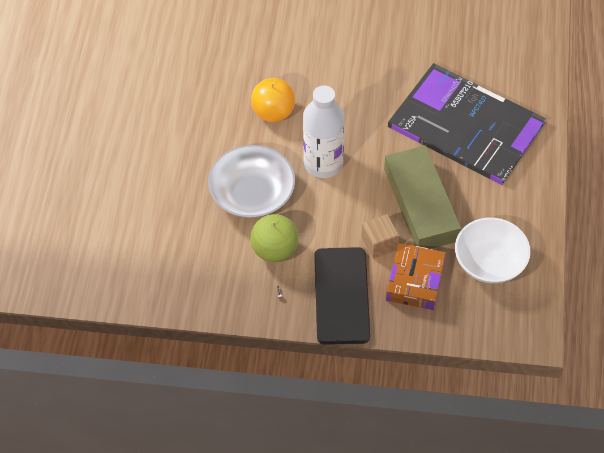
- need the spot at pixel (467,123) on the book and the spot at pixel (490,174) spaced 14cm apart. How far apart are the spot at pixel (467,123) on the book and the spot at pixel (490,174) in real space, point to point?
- About 9cm.
